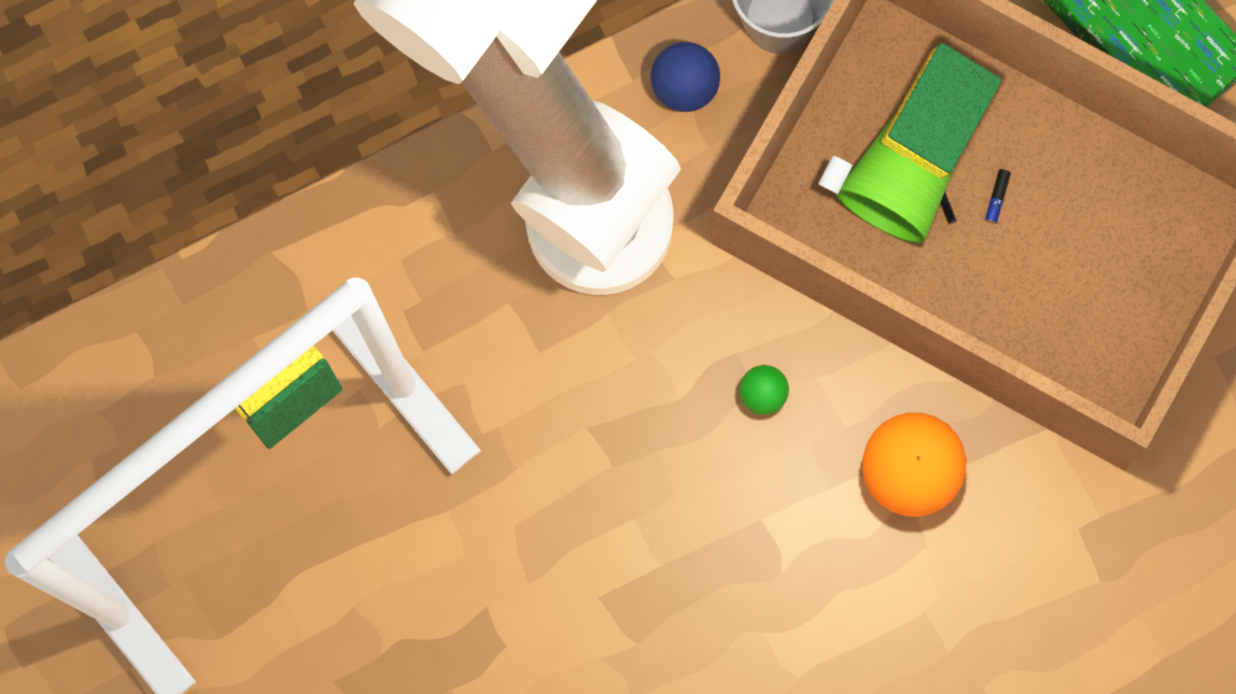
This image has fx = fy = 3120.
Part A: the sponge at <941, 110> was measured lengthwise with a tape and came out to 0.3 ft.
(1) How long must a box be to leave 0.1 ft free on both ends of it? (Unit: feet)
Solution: 0.5 ft
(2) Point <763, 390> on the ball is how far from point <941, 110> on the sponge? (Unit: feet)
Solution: ~0.8 ft
